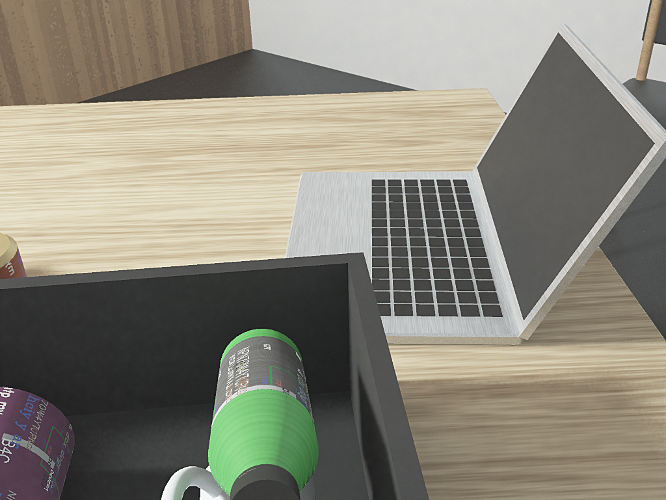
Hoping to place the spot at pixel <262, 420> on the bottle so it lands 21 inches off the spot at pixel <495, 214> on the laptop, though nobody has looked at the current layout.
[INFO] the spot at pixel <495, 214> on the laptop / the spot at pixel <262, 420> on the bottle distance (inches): 18
